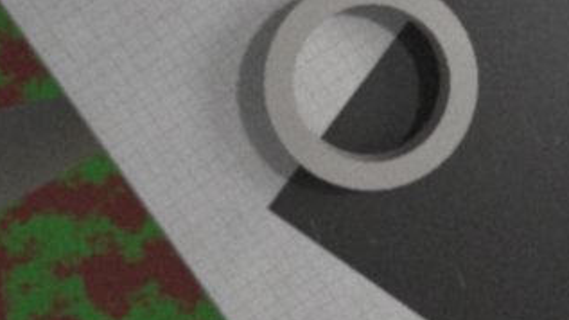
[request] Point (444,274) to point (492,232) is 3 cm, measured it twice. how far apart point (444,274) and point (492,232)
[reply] 3 cm
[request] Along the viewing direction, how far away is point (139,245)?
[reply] roughly 110.2 cm
